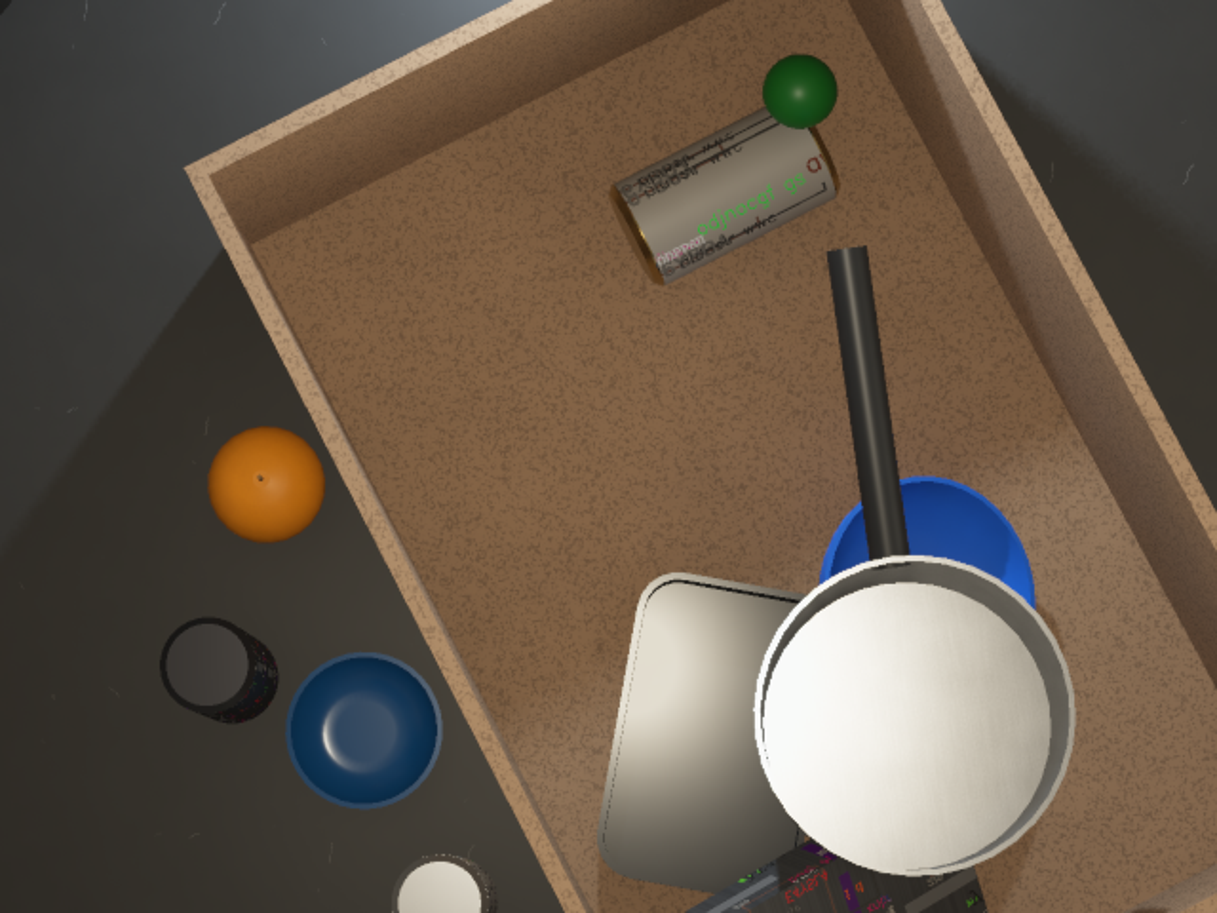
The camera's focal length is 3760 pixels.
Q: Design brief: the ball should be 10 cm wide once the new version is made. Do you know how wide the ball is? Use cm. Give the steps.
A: Depth ≈ 212.8 cm
Edge pixels: (773, 117), (825, 64)
Apparent size = √((825 - 773)² + (117 - 64)²) = 74 px
True size = depth × apparent size / focal length = 212.8 × 74 / 3760 = 4.2 cm
